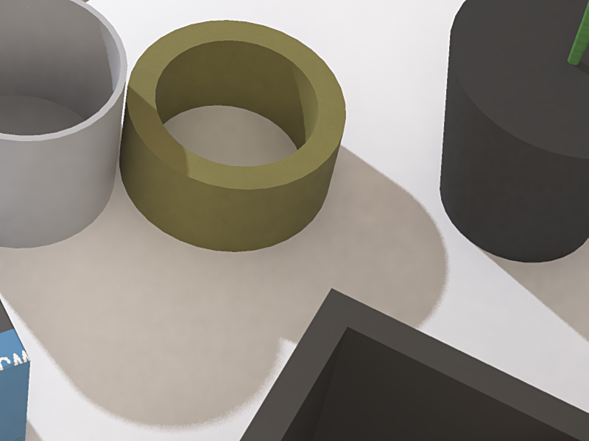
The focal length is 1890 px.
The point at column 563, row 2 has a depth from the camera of 86.7 cm.
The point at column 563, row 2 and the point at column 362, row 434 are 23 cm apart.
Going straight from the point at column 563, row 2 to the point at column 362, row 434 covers 23 cm.
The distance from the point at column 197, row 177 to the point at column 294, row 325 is 8.1 cm.
